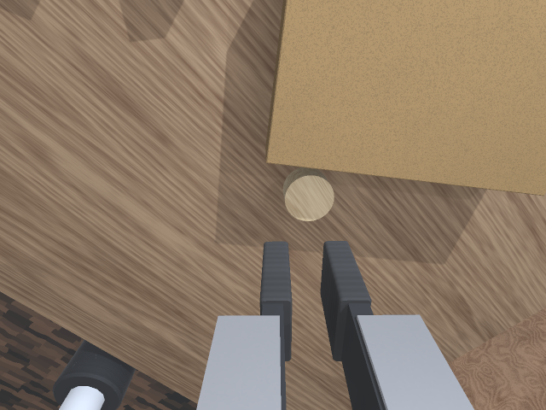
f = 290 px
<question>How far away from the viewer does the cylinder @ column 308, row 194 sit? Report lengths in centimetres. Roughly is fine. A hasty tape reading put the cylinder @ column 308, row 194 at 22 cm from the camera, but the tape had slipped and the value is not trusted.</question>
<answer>28</answer>
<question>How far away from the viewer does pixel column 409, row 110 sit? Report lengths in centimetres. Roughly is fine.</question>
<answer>22</answer>
